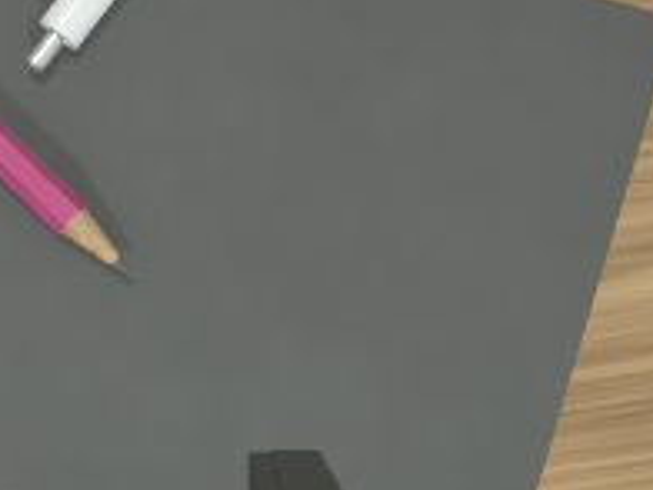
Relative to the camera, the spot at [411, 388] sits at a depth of 0.393 meters.
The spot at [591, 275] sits 0.4 meters from the camera.
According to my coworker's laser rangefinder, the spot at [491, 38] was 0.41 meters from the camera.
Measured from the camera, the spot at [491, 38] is 0.41 meters away.
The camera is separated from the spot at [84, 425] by 0.388 meters.
